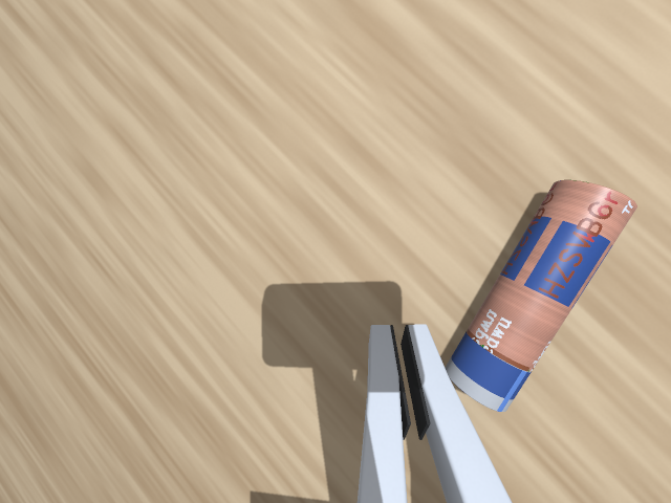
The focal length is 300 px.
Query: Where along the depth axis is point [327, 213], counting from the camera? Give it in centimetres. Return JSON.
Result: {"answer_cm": 12}
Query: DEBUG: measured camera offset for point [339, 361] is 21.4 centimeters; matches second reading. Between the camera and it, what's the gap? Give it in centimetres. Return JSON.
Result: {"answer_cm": 21.4}
